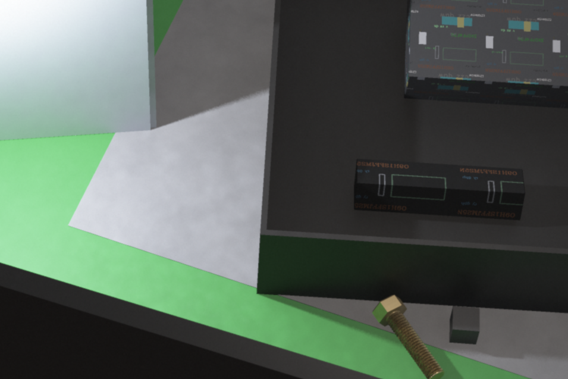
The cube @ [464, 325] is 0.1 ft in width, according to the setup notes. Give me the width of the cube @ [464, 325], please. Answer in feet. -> 0.1
